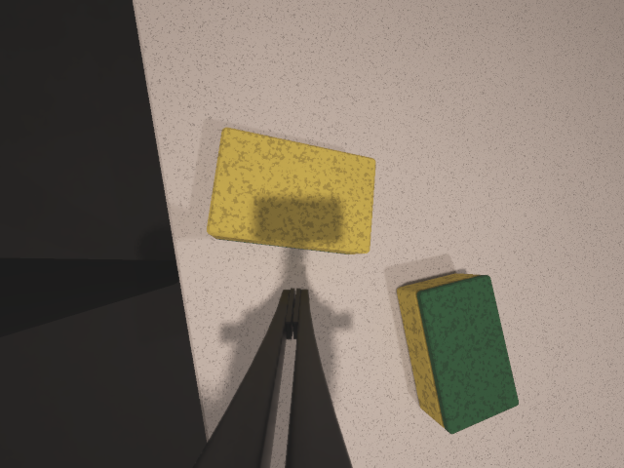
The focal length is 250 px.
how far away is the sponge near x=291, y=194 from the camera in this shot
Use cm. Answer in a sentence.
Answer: That's 16.6 centimetres.
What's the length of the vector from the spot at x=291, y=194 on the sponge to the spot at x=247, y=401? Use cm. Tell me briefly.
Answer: Looks like 12.2 centimetres.
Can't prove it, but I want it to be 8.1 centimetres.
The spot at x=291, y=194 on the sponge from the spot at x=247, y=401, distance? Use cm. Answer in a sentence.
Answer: The distance is about 12.2 centimetres.
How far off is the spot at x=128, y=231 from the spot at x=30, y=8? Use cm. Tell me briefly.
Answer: Around 85.5 centimetres.
